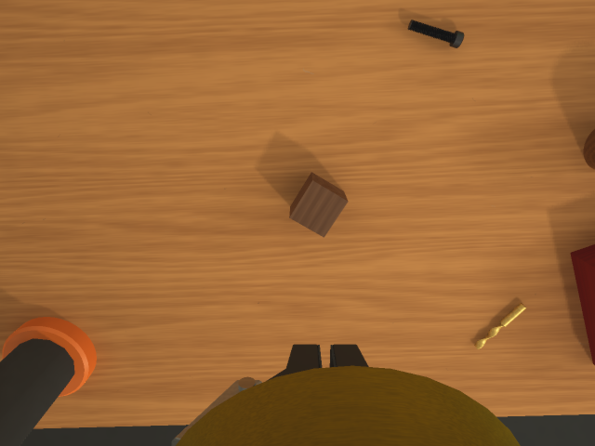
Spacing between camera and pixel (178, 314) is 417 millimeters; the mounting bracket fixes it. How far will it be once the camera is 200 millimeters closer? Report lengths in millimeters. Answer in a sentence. That would be 217 millimeters.
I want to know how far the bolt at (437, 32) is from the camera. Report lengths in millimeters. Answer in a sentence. The depth is 319 millimeters.
